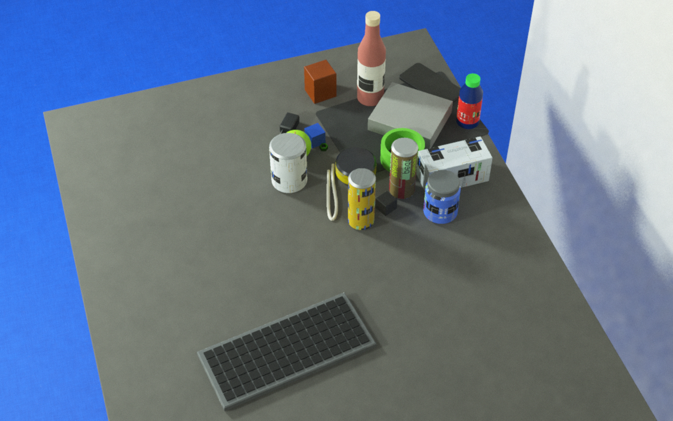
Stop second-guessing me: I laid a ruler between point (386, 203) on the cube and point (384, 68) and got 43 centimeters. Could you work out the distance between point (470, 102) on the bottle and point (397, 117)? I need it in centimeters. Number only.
21

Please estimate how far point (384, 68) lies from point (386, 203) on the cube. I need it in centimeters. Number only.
43

